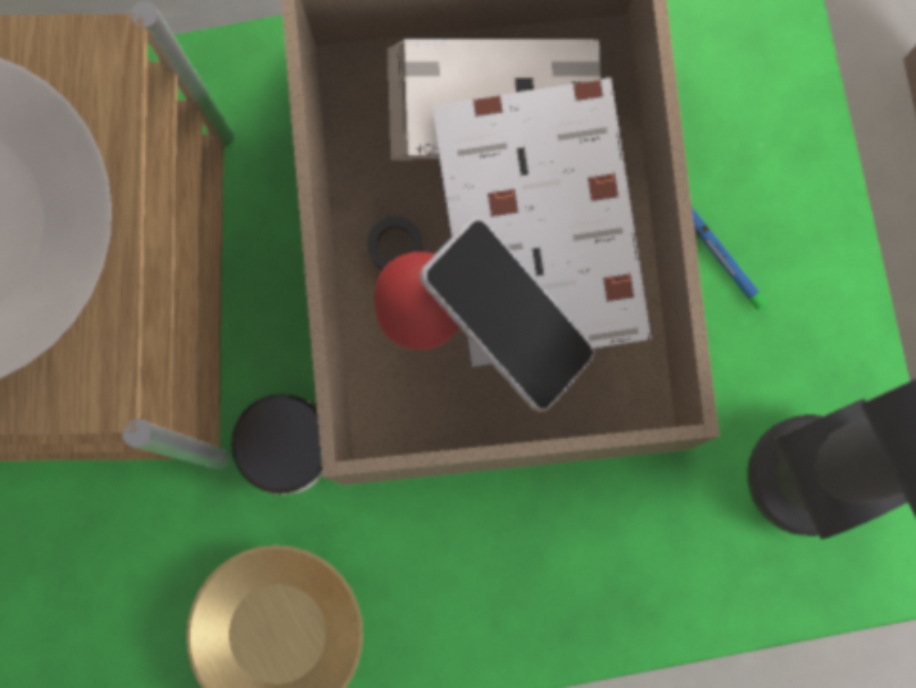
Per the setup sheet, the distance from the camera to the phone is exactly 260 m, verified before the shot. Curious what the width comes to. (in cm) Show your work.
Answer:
260 m can't be right, so I'll go by the picture.
Distance: about 154.0 cm
Endpoints: (476, 343), (541, 285)
Apparent span = sqrt((541 - 476)^2 + (343 - 285)^2) = 87 px
Focal length: about 1980 px
Physical span = distance * apparent span / focal length = 154.0 * 87 / 1980 = 6.8 cm
